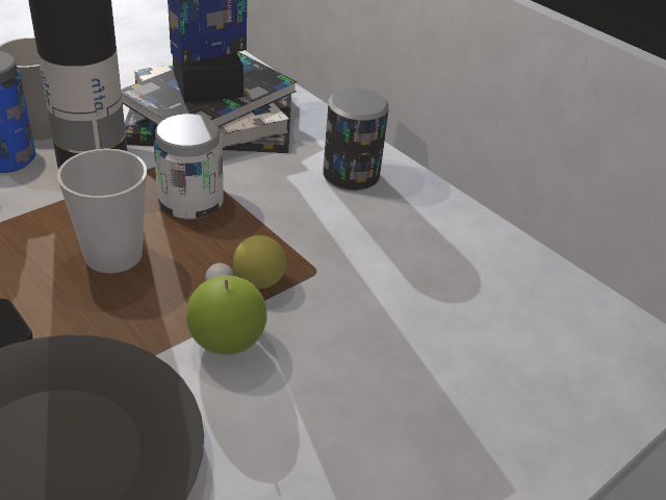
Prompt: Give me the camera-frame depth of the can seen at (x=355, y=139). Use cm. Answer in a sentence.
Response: It's about 96.3 cm away.

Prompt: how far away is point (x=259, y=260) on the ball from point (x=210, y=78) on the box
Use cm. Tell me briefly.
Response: Just about 32.3 cm.

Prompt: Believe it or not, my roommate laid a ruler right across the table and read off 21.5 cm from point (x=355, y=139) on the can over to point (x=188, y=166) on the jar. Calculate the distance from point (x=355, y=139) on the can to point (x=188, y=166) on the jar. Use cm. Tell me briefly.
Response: 21.5 cm

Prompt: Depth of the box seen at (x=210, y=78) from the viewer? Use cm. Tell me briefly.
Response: 109 cm.

